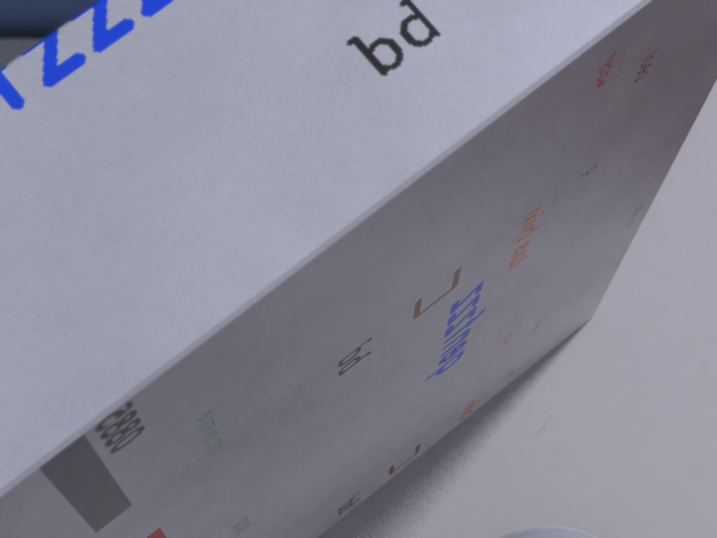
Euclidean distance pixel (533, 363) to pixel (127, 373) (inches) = 12
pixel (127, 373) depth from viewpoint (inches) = 10
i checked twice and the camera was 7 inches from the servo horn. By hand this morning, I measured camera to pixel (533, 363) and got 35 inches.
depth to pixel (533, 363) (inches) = 35
